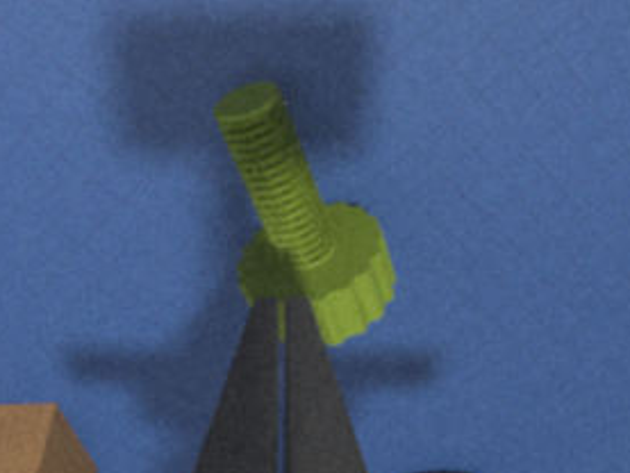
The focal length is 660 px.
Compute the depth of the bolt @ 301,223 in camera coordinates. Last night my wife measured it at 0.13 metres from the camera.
0.13 metres

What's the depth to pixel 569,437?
Roughly 0.221 metres

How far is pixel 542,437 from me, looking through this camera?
Roughly 0.22 metres

